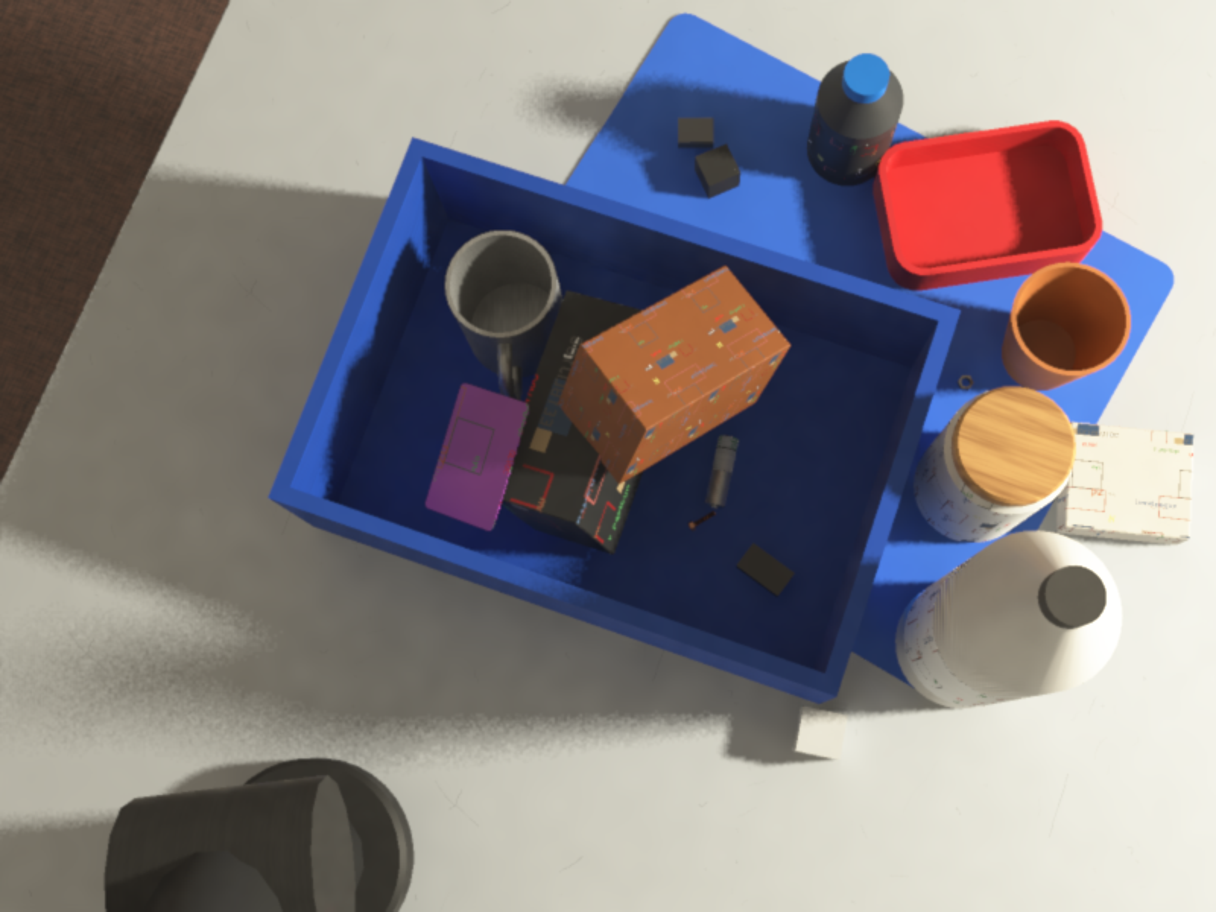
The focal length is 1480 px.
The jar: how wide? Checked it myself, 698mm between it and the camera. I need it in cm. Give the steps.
Depth = 69.8 cm, as given
Opposite edges: (950, 421), (1037, 508)
Size in pixels = √((1037 - 950)² + (508 - 421)²) = 123 px
Physical size = depth × size in pixels / focal length = 69.8 × 123 / 1480 = 5.8 cm
